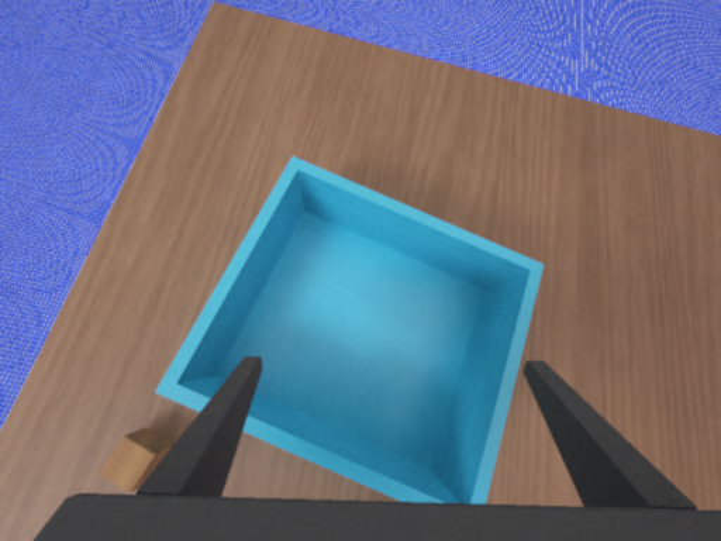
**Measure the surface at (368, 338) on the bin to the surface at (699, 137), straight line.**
36.6 cm

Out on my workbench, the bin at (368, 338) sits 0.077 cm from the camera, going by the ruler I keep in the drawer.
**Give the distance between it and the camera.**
About 20 cm, going by the photo. Is 0.077 cm a typo?

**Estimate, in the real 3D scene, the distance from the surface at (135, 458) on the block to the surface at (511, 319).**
21.1 cm

